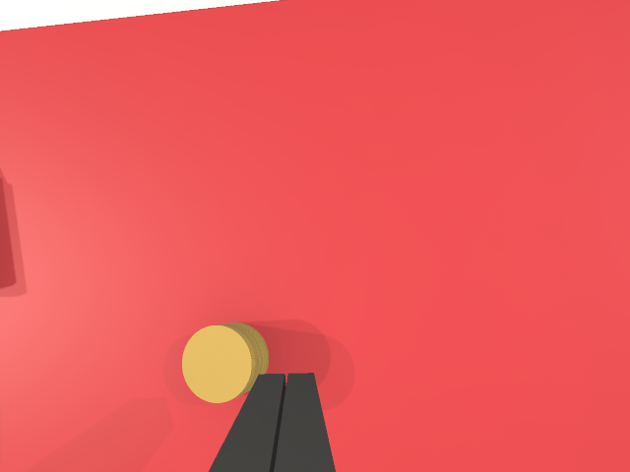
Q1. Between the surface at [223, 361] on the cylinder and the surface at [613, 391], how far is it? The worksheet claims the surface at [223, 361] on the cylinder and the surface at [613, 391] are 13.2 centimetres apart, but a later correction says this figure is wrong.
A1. About 16.3 centimetres.

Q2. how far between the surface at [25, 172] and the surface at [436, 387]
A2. Estimated: 25.6 centimetres.

